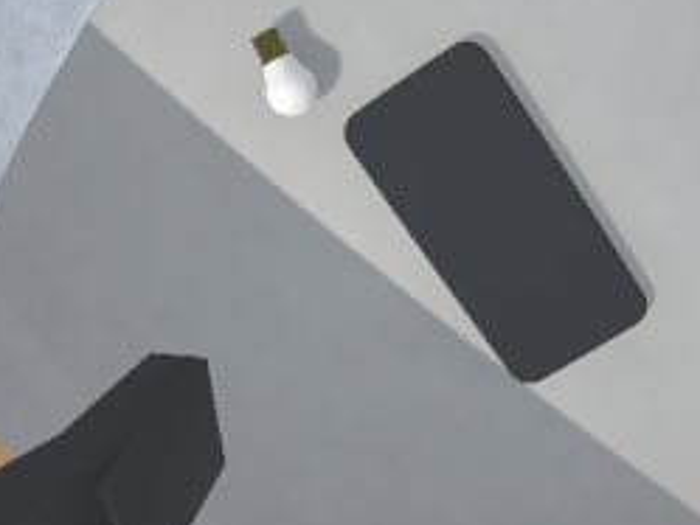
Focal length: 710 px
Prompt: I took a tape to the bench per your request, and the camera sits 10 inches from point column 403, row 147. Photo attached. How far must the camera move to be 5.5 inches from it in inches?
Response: That comes to 4.5 inches.

